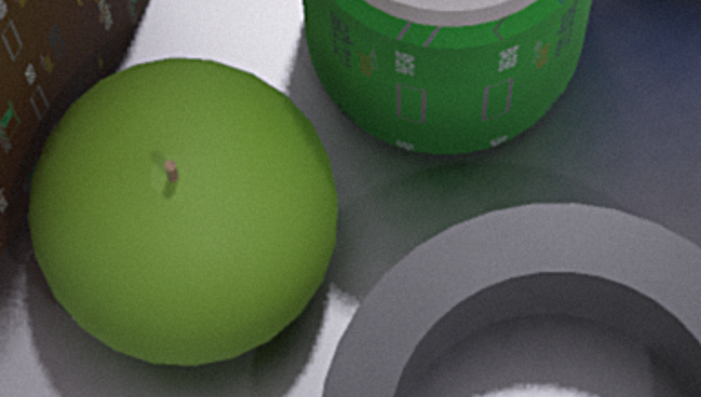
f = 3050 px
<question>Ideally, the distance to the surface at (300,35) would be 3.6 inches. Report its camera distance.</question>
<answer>Approx. 29.4 inches</answer>
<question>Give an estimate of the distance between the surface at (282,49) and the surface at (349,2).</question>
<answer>Approx. 4 inches</answer>
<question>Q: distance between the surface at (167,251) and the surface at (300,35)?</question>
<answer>Approx. 3.8 inches</answer>
